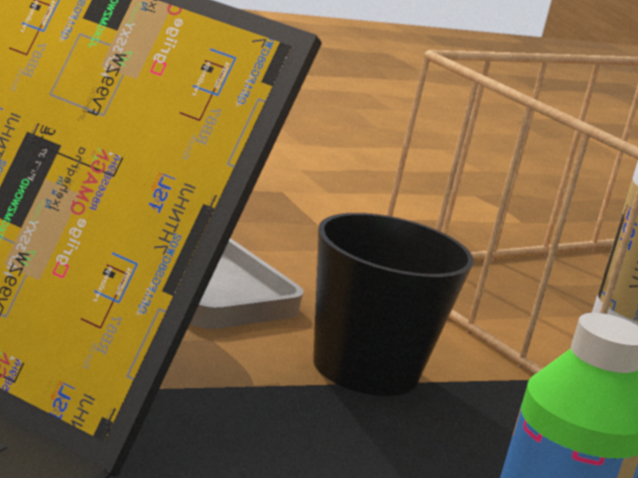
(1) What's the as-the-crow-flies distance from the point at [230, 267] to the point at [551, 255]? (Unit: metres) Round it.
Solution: 0.2 m
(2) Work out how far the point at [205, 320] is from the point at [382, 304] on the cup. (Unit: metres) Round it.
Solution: 0.12 m
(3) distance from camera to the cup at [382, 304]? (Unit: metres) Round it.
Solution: 0.71 m
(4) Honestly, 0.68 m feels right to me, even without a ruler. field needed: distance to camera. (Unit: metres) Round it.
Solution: 0.71 m
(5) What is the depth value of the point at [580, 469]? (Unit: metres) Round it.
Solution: 0.57 m
